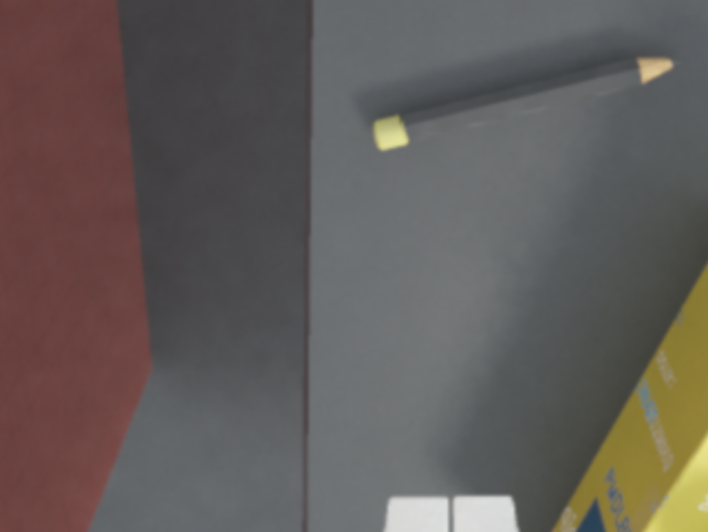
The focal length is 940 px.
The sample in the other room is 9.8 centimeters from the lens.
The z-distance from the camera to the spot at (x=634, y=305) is 32.5 centimeters.
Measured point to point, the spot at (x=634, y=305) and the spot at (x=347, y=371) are 10.6 centimeters apart.
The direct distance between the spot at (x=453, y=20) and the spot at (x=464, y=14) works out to 0.4 centimeters.
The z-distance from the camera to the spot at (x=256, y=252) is 135.2 centimeters.
